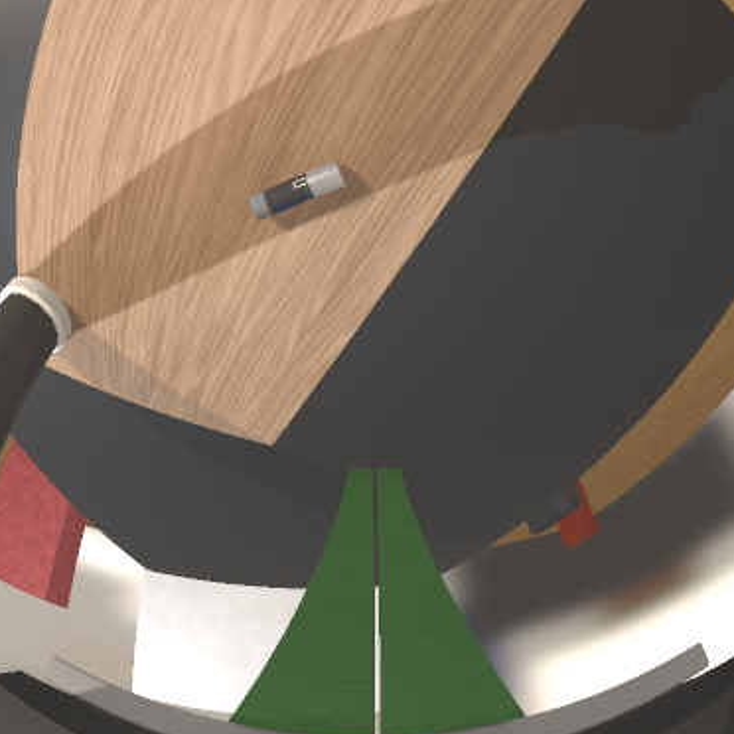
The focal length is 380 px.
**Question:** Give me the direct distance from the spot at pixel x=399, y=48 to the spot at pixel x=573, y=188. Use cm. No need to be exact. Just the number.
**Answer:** 18

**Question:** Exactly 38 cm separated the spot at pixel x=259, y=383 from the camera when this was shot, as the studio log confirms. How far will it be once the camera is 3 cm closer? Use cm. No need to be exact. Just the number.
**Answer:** 35

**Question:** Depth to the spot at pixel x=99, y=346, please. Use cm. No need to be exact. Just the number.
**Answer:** 32

